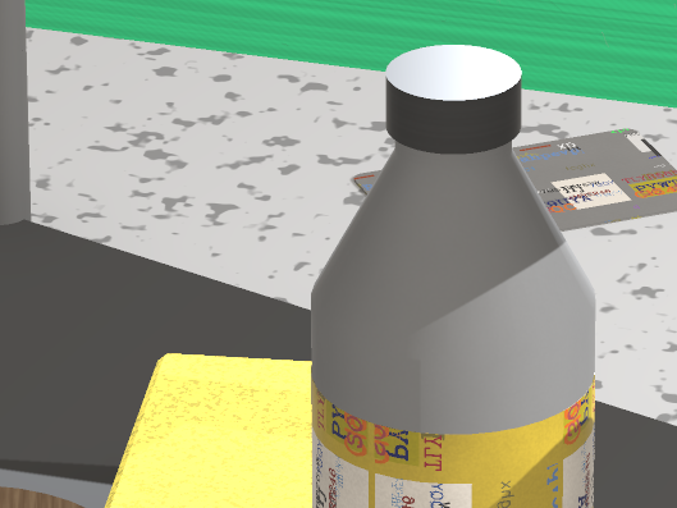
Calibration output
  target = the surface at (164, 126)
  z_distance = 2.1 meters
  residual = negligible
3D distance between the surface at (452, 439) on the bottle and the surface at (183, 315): 0.3 meters
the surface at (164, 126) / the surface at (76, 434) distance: 0.2 meters
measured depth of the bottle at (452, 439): 1.6 meters
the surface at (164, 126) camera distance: 2.1 meters
